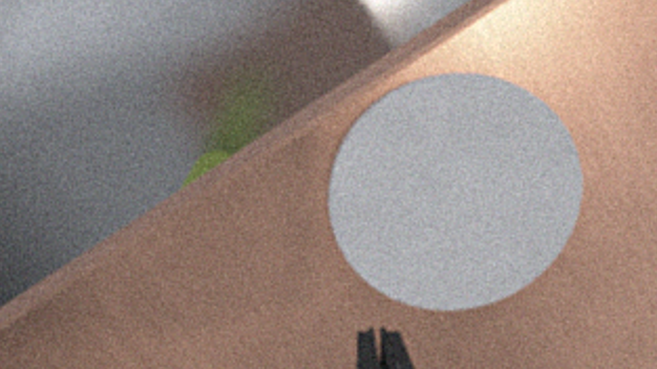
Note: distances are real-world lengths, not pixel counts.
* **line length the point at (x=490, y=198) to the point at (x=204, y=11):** 0.817 m
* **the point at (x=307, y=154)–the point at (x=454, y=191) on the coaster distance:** 0.051 m
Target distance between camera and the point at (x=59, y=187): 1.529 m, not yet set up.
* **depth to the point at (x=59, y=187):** 1.031 m
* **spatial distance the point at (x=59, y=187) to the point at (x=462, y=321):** 0.943 m
